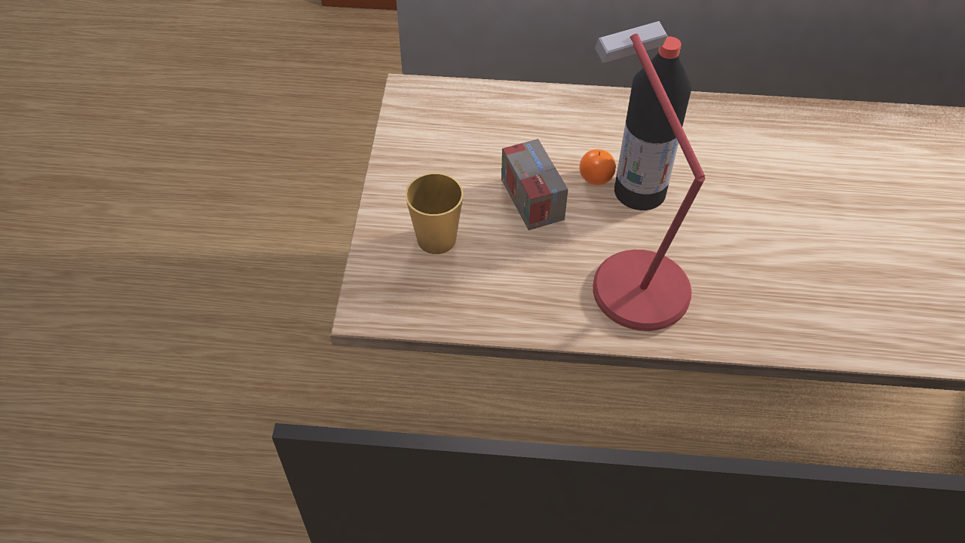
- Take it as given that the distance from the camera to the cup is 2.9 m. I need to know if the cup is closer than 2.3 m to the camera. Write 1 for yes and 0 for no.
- 0
